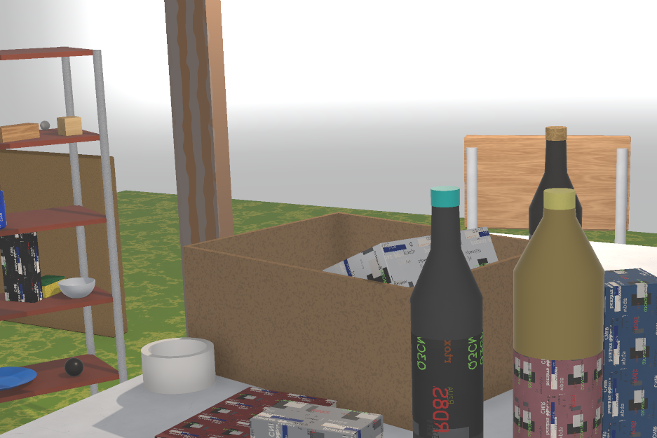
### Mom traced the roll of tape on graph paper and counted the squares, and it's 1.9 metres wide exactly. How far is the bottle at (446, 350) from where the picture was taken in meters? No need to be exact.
1.3 metres or so.

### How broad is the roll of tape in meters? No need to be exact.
I think there's been a mix-up: it looks like 0.1 metres, not 1.9 metres.

